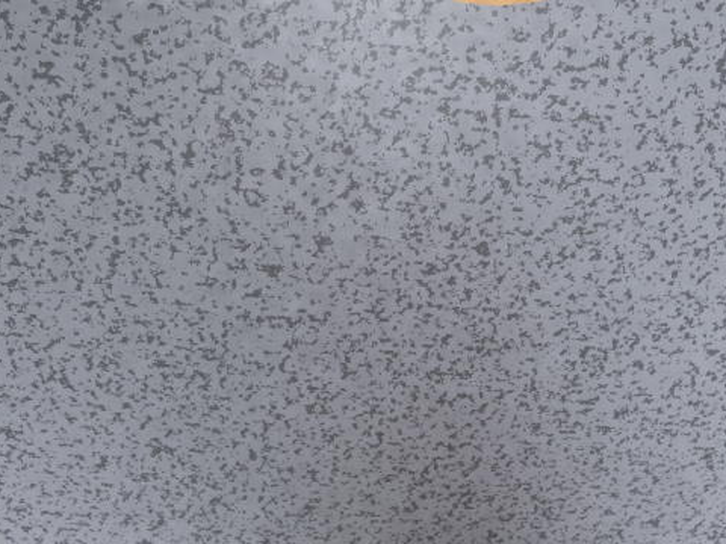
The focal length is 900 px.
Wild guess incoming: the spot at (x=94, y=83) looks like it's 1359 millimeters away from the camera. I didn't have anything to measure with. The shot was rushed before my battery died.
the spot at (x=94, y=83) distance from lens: 213 millimeters
